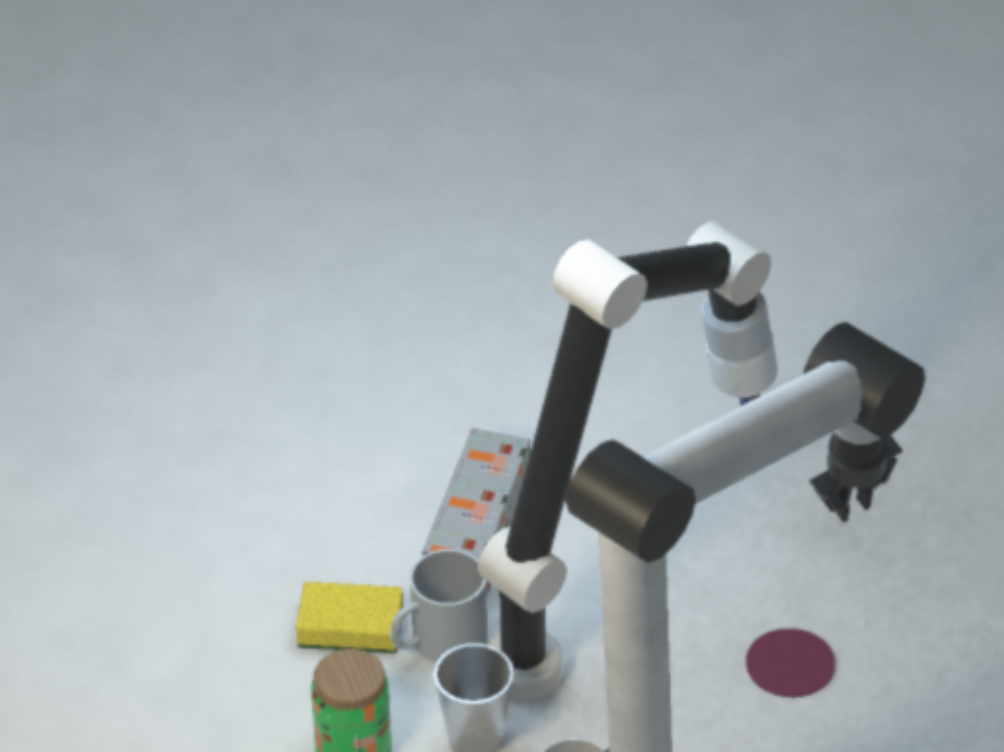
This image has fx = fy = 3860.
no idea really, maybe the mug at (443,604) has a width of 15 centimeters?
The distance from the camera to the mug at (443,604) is 426 centimeters.
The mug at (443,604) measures 9 centimeters across.
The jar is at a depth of 413 centimeters.
